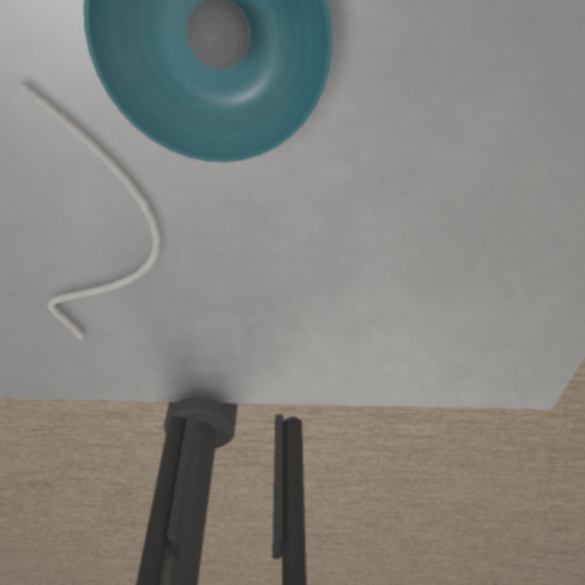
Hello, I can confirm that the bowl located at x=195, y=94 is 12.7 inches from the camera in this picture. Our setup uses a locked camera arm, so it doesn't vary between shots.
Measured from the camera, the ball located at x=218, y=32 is 10.5 inches away.
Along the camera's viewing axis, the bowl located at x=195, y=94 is 12.7 inches out.
